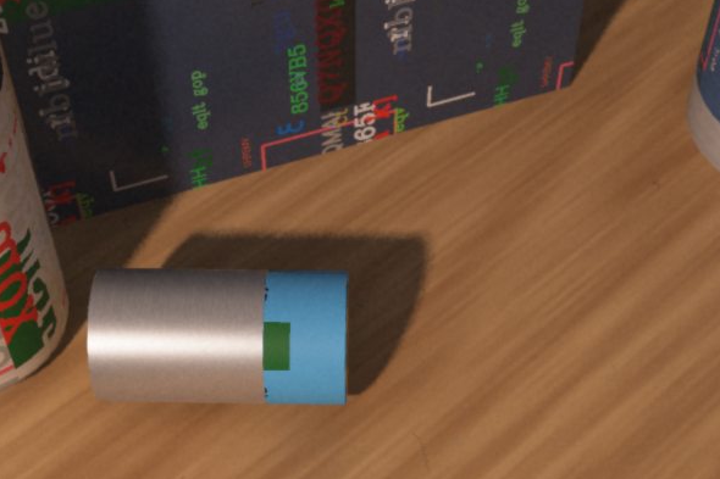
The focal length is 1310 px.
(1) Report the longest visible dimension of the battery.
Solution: 6.1 centimeters
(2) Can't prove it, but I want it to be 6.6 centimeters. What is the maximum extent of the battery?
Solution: 6.1 centimeters
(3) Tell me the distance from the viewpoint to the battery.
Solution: 30.7 centimeters
